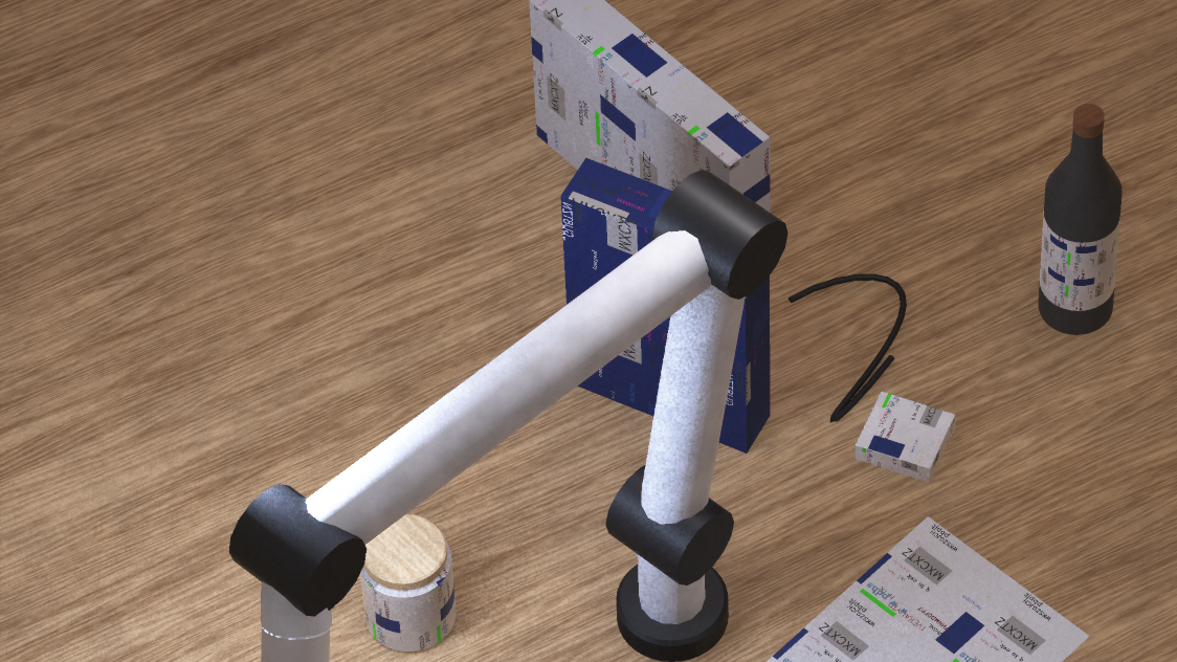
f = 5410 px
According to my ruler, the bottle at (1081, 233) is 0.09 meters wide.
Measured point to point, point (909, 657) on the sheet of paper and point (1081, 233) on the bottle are 0.56 meters apart.
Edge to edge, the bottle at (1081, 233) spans 0.09 meters.
